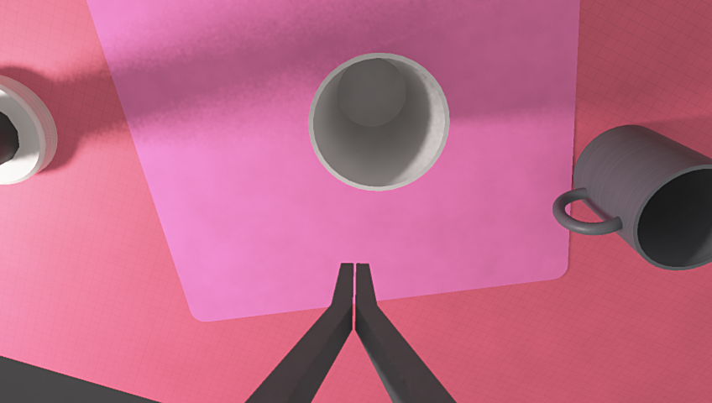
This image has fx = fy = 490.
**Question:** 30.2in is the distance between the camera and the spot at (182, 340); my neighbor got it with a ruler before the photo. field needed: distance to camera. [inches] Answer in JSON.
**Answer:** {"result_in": 30.2}

